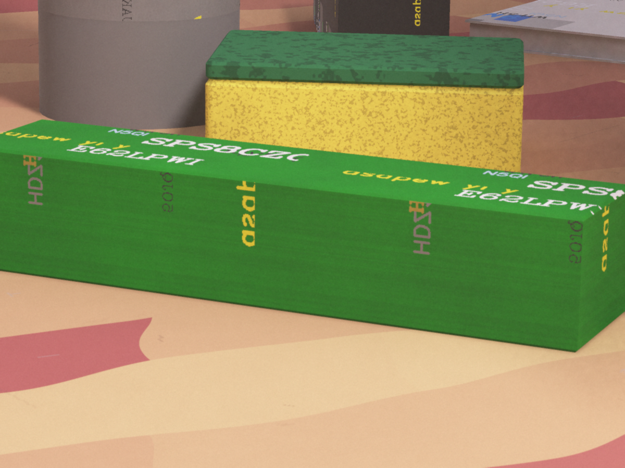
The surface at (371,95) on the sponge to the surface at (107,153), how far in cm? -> Around 15.2 centimeters, point to point.
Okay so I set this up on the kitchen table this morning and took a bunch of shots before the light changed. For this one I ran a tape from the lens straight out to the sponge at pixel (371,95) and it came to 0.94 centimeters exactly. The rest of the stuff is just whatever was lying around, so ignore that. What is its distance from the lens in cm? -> Roughly 78.3 centimeters. The 0.94 centimeters figure must have the wrong number or unit.
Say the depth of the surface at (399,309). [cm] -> Maybe 61.6 centimeters.
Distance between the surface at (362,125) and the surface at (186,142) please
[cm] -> About 12.8 centimeters apart.
